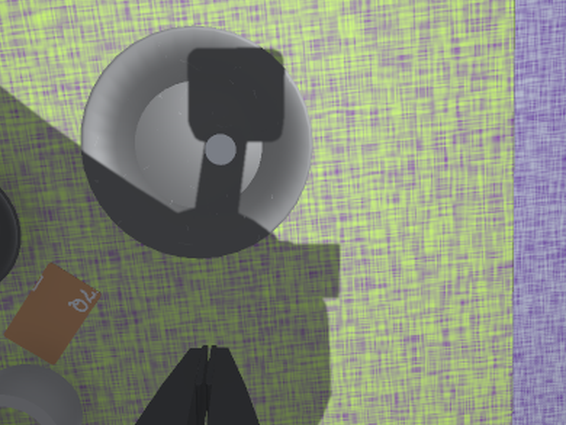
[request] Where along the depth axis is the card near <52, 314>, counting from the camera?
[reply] Around 427 millimetres
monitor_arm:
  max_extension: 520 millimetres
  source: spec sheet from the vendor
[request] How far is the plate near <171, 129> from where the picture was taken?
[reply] Around 396 millimetres
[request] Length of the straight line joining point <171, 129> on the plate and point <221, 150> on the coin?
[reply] Around 44 millimetres
